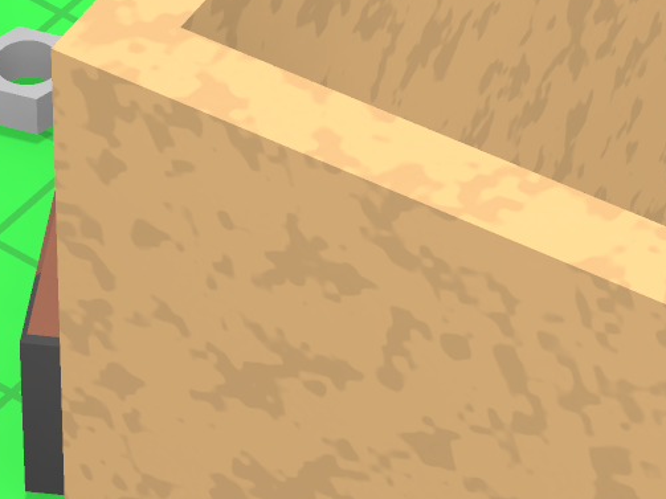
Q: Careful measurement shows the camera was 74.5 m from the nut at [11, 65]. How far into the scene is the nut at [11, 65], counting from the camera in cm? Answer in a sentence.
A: It looks closer to 74.5cm, so I'd double-check that 74.5 m.
